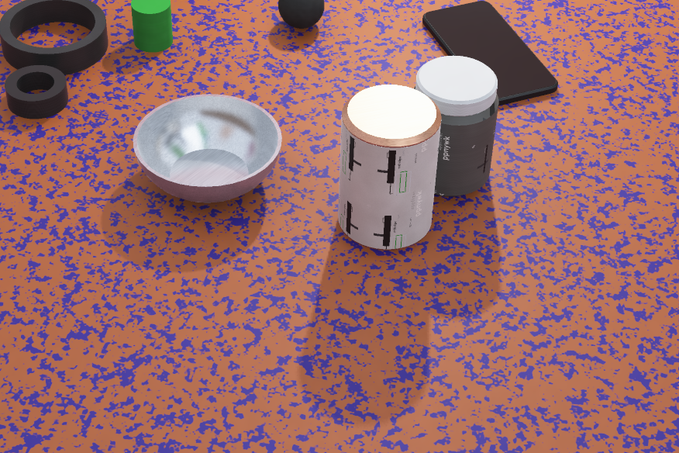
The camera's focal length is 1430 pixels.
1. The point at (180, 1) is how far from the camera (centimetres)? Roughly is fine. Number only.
136
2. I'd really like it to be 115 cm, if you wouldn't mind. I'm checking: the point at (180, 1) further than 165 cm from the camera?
no
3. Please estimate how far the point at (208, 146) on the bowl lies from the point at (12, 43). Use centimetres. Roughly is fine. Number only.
21
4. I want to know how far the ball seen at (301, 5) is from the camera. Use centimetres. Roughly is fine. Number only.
130
